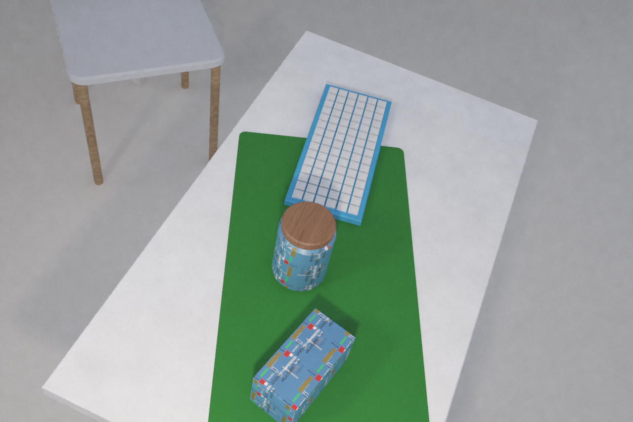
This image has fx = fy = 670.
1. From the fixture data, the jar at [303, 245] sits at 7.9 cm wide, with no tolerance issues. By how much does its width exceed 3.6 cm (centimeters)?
4.3 cm
